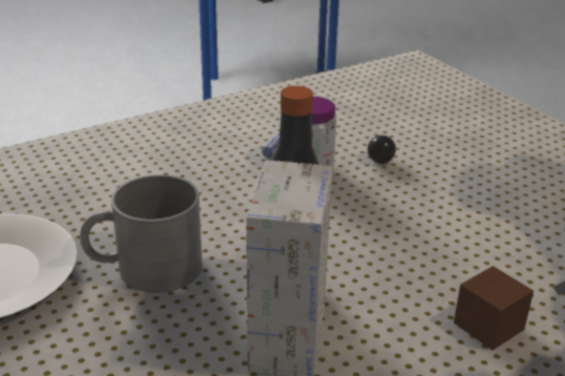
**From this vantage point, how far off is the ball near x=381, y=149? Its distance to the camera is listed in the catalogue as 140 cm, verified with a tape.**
140 cm

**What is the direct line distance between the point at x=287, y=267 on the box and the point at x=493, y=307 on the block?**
29 cm

